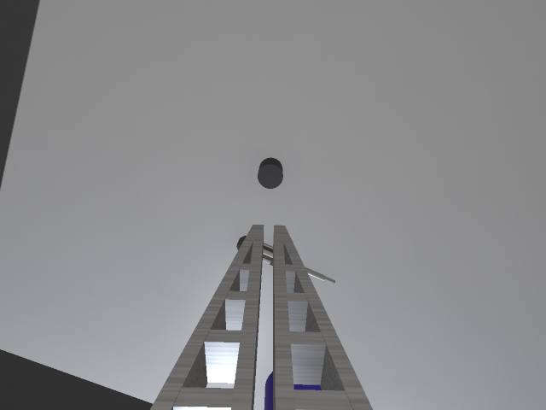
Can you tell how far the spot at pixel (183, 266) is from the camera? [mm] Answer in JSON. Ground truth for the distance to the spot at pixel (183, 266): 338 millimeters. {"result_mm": 338}
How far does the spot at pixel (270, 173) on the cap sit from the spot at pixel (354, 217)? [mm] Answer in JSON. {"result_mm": 109}
